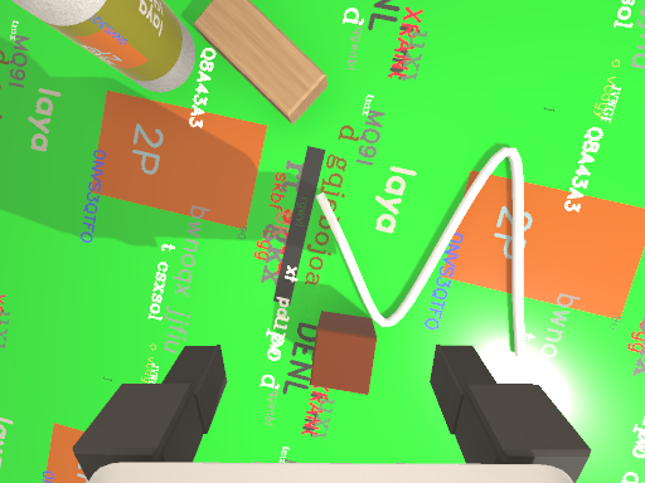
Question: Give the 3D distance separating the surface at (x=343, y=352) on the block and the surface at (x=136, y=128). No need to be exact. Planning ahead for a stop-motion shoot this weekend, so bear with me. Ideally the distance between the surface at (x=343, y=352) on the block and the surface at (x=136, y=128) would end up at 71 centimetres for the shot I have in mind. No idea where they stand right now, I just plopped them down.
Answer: Approx. 19 centimetres.

